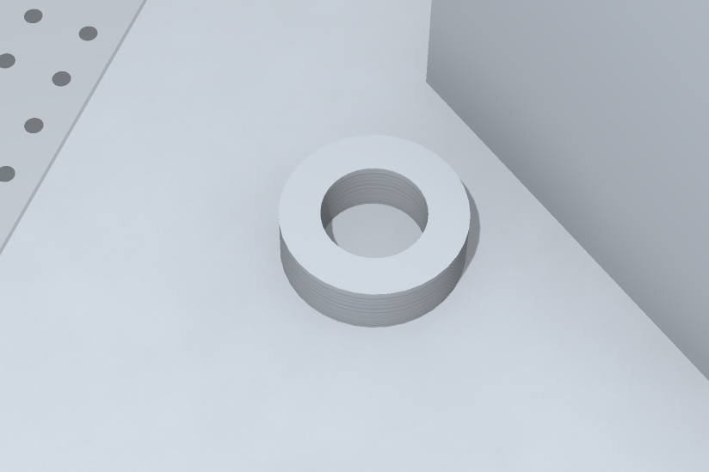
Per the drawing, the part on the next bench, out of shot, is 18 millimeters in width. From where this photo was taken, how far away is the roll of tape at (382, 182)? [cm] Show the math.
Physical span ≈ 5.5 cm
Edges: (280, 231), (468, 231)
Apparent span = 468 − 280 = 188 px
Focal length ≈ 1880 px
Depth = focal length × physical span / apparent span = 1880 × 5.5 / 188 = 55.0 cm
